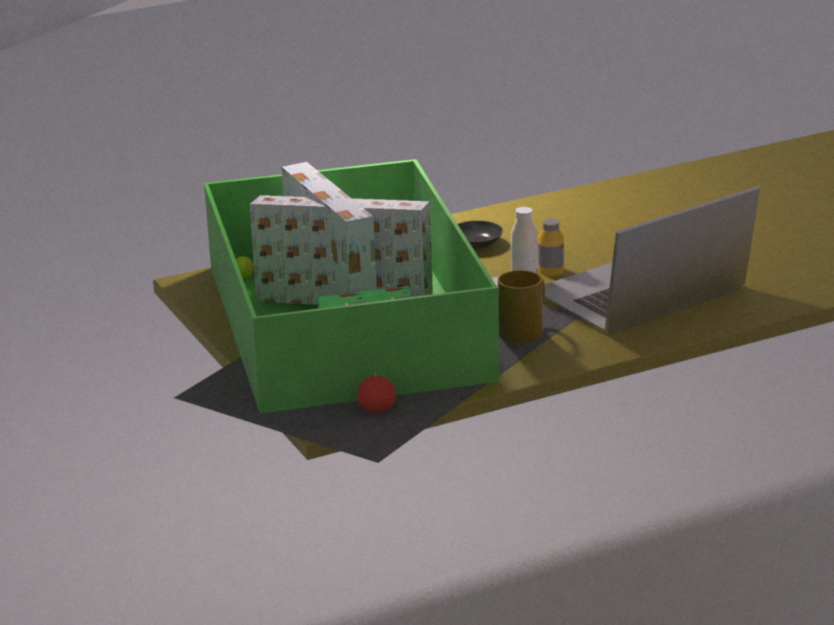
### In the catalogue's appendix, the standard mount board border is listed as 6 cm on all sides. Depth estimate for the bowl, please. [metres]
About 3.92 meters

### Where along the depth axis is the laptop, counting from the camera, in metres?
About 3.51 meters

